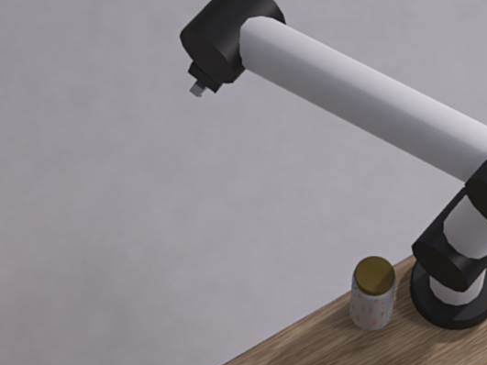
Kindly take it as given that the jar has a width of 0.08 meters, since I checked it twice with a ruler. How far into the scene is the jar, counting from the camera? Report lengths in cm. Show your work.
Actual size = 8.0 cm (from the question)
Edge pixels: (351, 290), (393, 295)
Size in pixels = √((393 − 351)² + (295 − 290)²) = 42 px
Focal length ≈ 2220 px
Distance = focal length × actual size / size in pixels = 2220 × 8.0 / 42 = 422.9 cm
